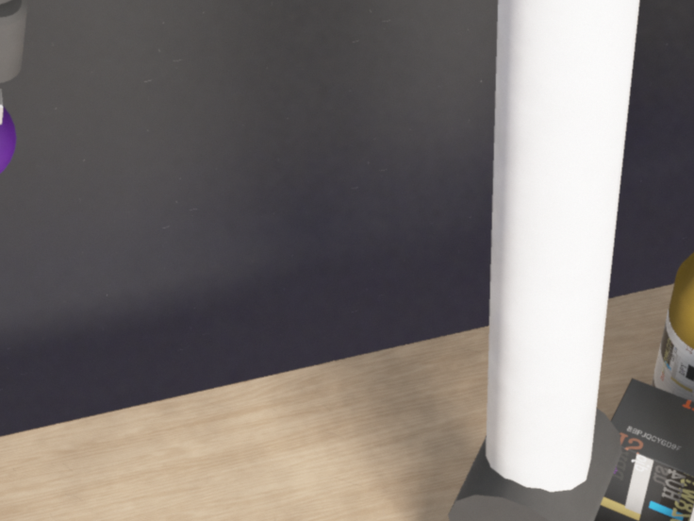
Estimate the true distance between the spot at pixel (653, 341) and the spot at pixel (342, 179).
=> 12.1 inches
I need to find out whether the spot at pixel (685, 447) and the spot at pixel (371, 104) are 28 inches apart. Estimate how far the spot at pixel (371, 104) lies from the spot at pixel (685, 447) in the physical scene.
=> 16.4 inches
